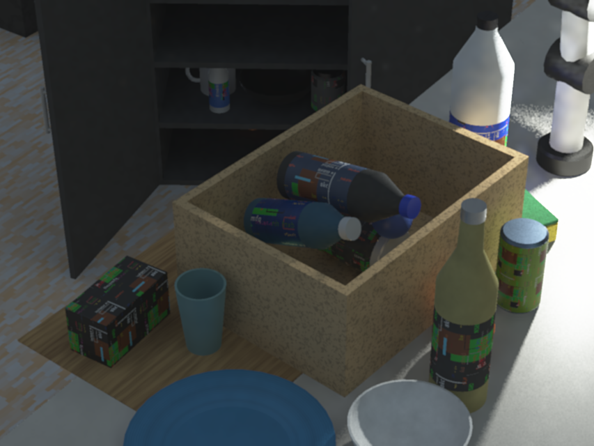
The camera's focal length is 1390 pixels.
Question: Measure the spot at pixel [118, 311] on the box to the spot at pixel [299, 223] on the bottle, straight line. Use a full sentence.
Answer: The vector from the spot at pixel [118, 311] on the box to the spot at pixel [299, 223] on the bottle has a length of 0.26 metres.

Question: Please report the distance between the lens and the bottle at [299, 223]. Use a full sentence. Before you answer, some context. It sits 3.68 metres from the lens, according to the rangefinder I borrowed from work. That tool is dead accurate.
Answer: The camera is separated from the bottle at [299, 223] by 3.68 metres.

